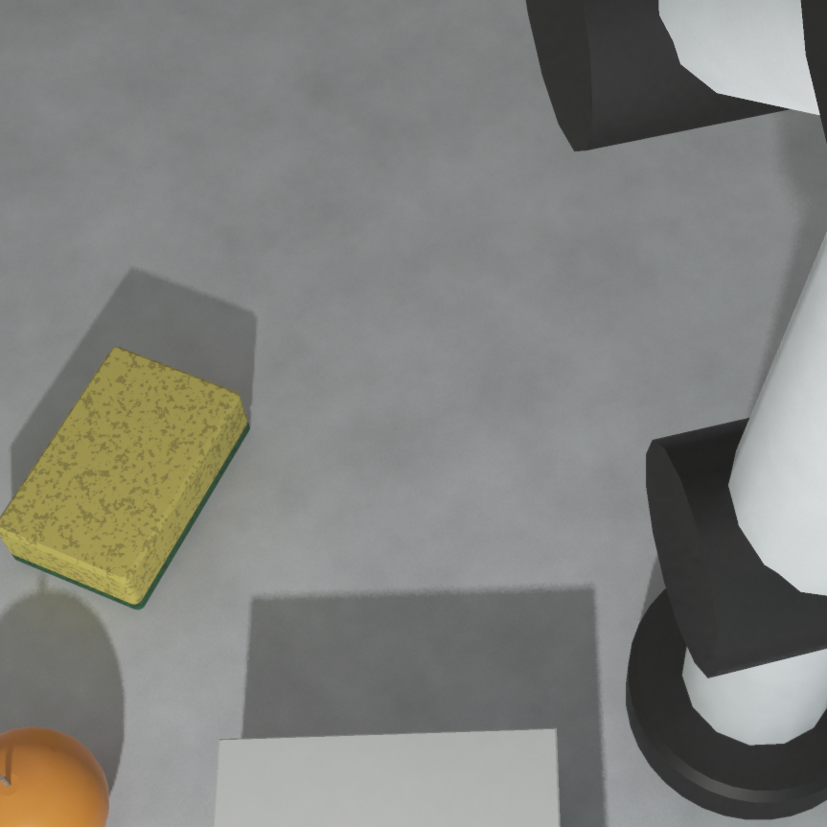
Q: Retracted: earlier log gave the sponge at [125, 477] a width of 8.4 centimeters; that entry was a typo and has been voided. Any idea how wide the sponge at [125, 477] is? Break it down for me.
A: Distance ≈ 79.0 cm
Edge pixels: (55, 433), (196, 517)
Apparent span = √((196 - 55)² + (517 - 433)²) = 164 px
Focal length ≈ 1620 px
Actual span = distance · apparent span / focal length = 79.0 · 164 / 1620 = 8.0 cm
